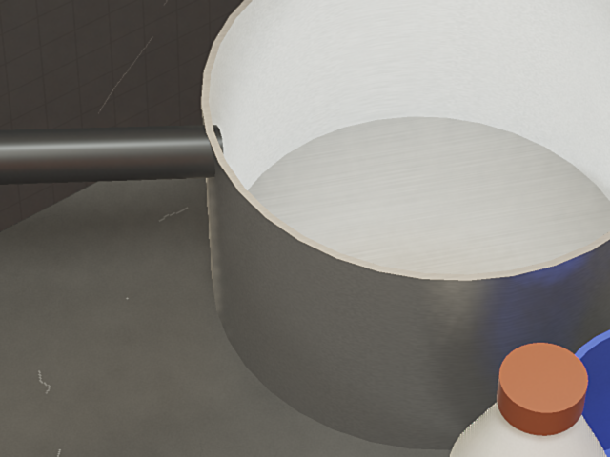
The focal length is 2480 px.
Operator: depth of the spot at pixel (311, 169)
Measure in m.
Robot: 1.143
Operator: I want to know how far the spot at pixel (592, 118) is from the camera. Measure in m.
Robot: 1.118
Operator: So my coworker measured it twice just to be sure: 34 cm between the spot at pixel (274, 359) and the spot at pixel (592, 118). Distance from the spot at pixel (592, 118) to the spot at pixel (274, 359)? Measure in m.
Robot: 0.34
